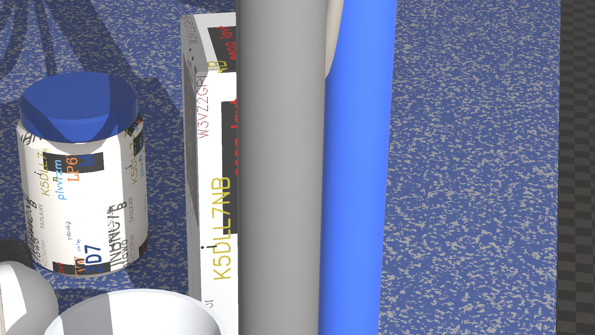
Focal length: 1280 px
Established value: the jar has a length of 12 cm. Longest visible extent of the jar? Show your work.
True size ≈ 12.0 cm (from the question)
There's nothing to calculate: the length is 12.0 cm.
